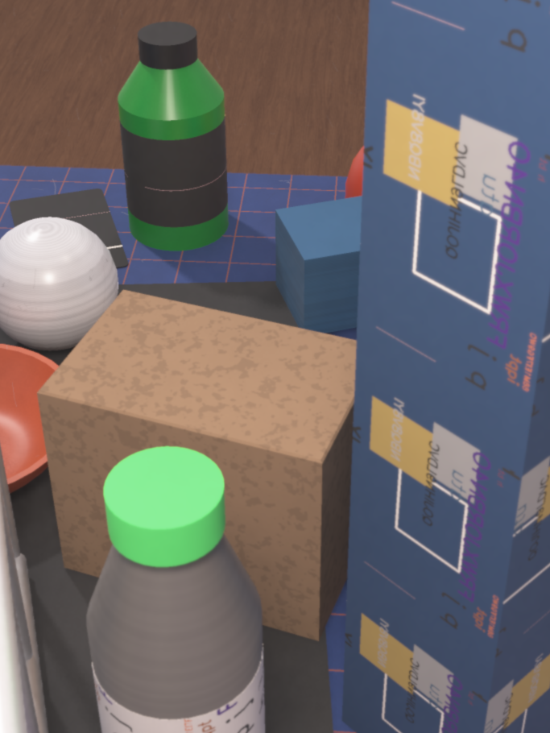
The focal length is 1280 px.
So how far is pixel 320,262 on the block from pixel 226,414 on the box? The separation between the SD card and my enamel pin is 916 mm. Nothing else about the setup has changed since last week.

Somewhere around 179 mm.

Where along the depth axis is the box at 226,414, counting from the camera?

440 mm from the camera.

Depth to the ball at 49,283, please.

I'd say 577 mm.

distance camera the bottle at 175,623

Somewhere near 324 mm.

